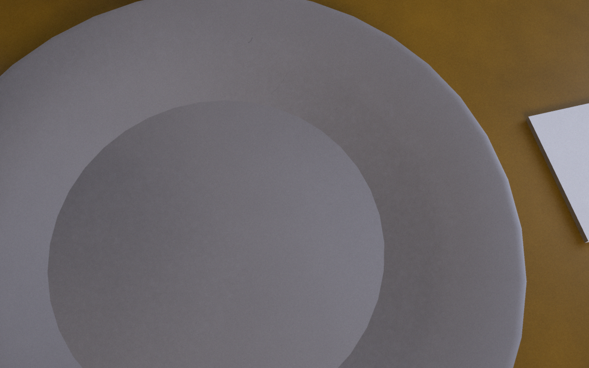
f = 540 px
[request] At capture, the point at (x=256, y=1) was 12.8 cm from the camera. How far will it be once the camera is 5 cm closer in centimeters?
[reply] 7.8 cm
